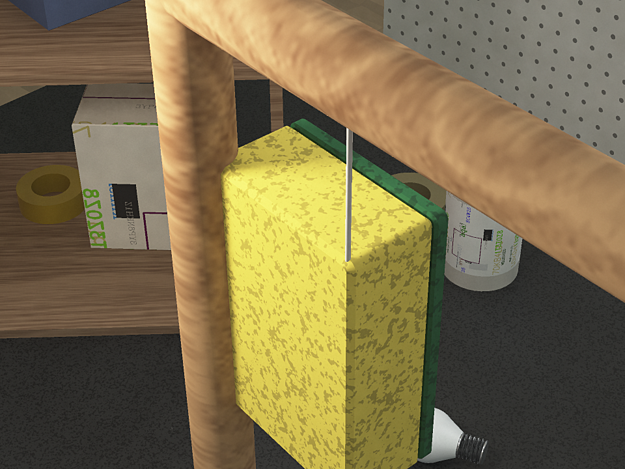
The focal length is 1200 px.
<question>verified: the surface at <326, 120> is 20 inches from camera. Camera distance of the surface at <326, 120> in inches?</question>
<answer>20 inches</answer>
